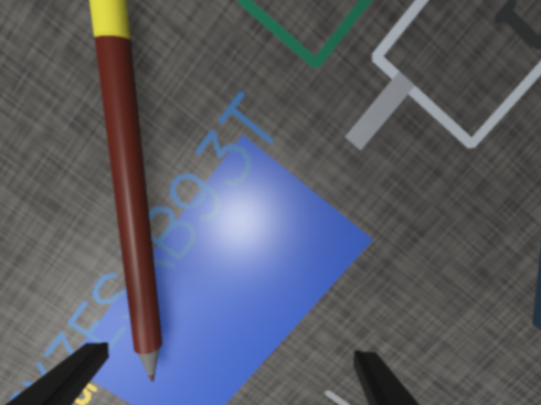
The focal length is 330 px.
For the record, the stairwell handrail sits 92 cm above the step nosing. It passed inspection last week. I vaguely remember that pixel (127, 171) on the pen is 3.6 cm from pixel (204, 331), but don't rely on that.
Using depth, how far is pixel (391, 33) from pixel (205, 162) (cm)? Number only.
7.2
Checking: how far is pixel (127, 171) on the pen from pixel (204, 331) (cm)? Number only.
6.5
